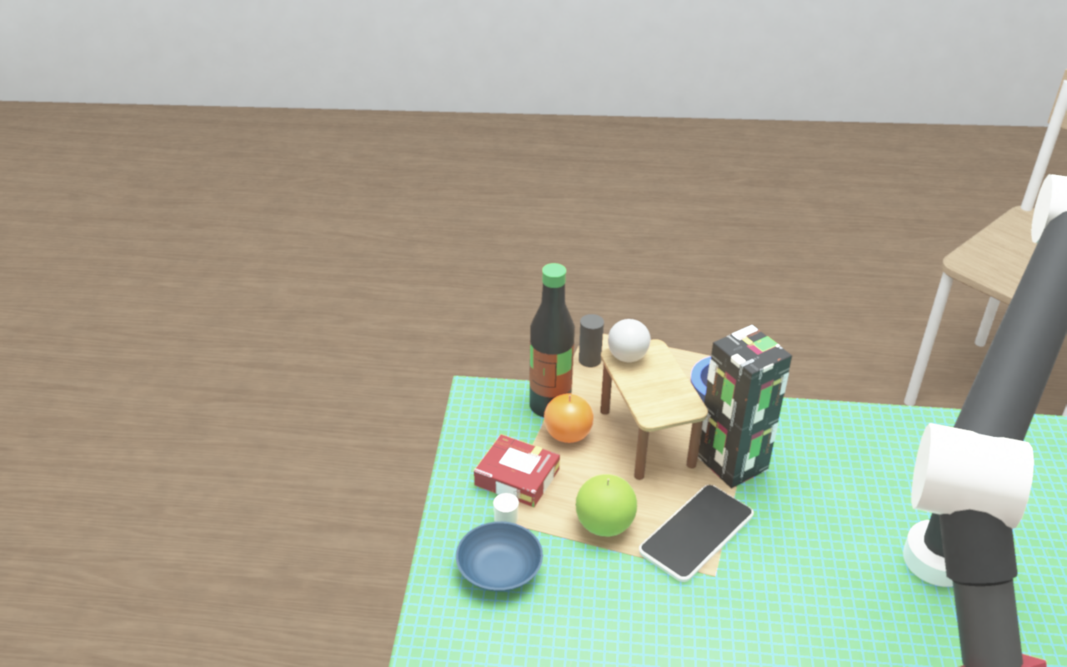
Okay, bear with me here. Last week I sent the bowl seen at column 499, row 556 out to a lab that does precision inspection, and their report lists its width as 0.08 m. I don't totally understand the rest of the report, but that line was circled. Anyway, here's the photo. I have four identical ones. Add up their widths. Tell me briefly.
That comes to 0.32 m.
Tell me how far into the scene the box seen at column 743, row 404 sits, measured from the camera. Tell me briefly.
1.01 m.
